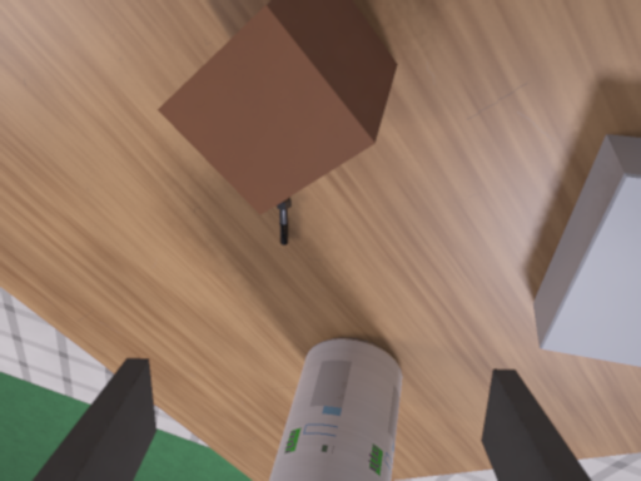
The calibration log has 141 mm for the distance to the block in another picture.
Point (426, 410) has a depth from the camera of 282 mm.
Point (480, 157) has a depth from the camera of 176 mm.
